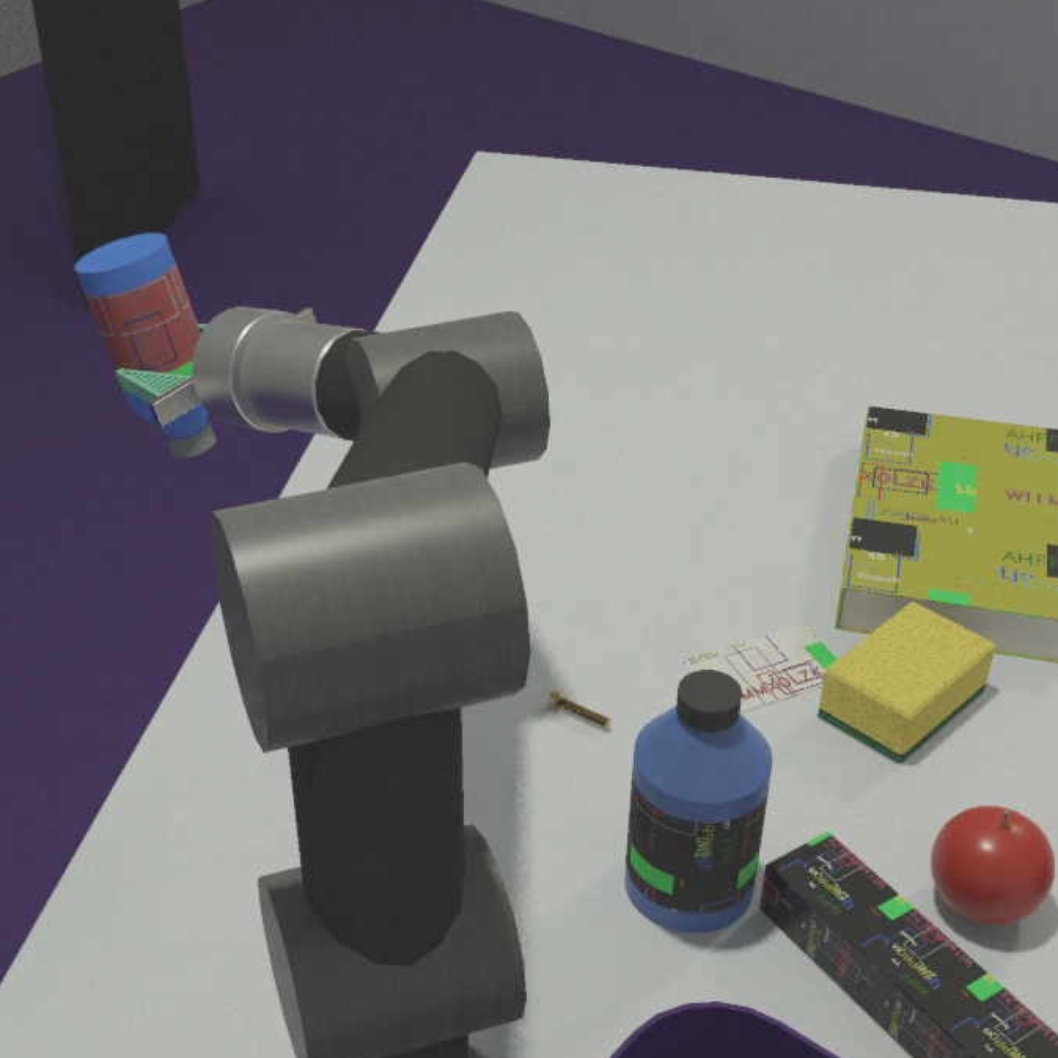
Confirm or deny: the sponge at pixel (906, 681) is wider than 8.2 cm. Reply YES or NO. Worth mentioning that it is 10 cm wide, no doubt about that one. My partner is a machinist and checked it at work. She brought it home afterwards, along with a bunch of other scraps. YES
